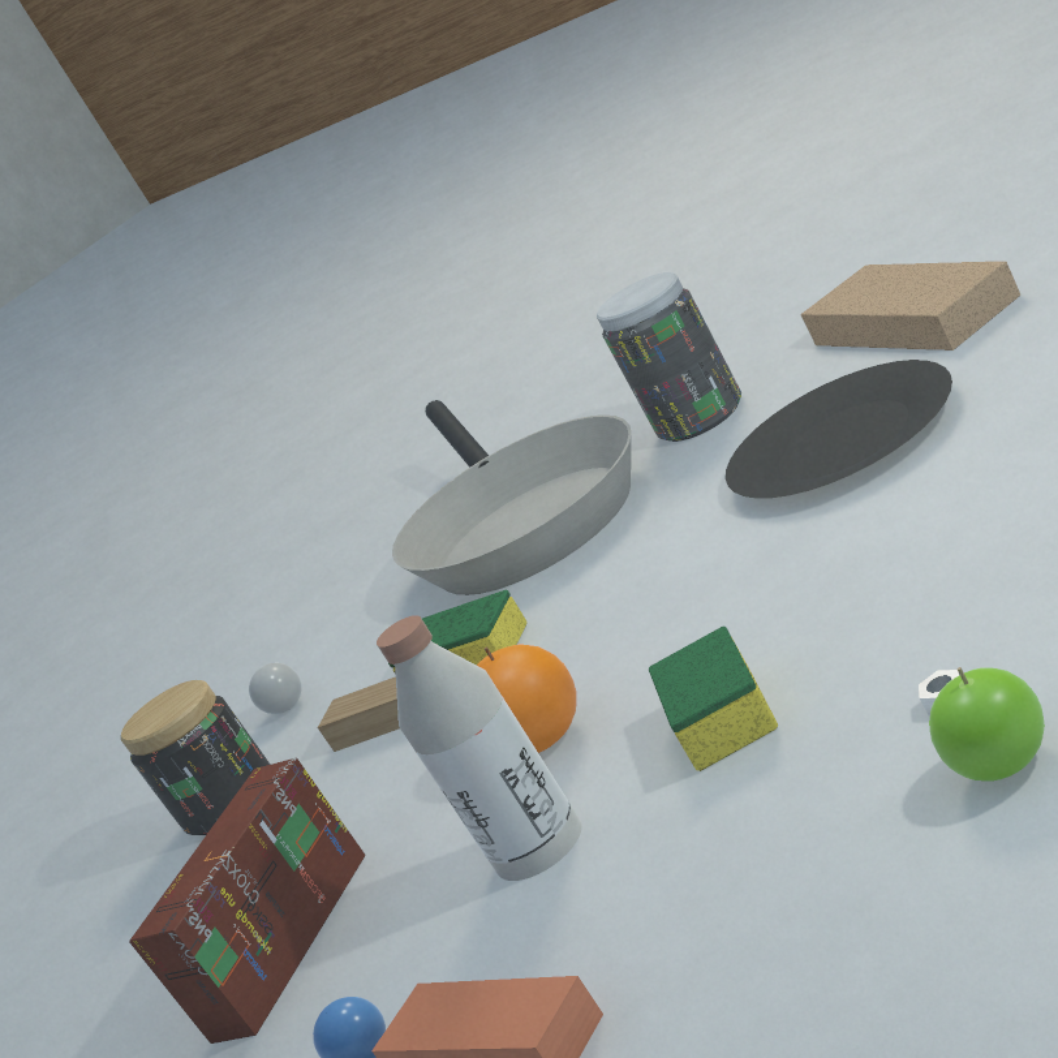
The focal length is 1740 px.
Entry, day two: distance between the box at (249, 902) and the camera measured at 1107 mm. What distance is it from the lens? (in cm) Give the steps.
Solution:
Depth: about 110.7 cm (your figure)
Answer: 110.7 cm
